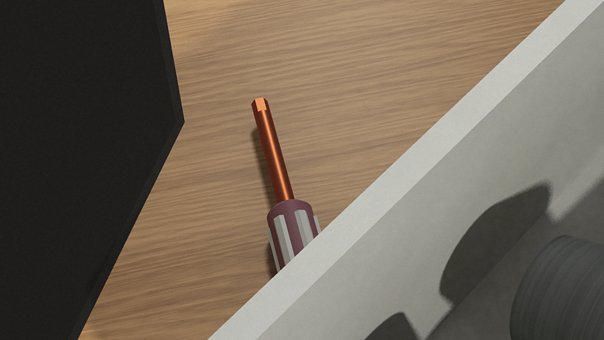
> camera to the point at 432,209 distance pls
39.4 cm
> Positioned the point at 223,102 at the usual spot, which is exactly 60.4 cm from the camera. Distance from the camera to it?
60.4 cm
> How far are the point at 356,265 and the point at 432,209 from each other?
4.7 cm
